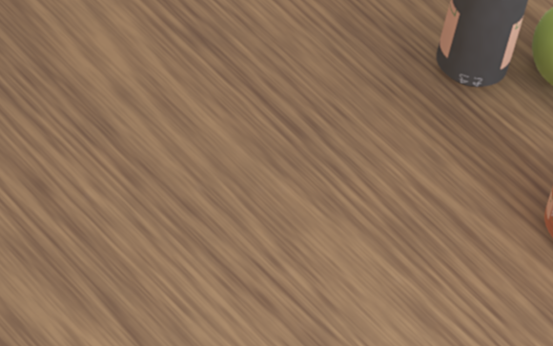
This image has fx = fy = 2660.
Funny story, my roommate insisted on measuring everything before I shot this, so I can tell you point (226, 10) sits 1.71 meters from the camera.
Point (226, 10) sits 1.71 meters from the camera.
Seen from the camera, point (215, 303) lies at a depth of 1.52 meters.
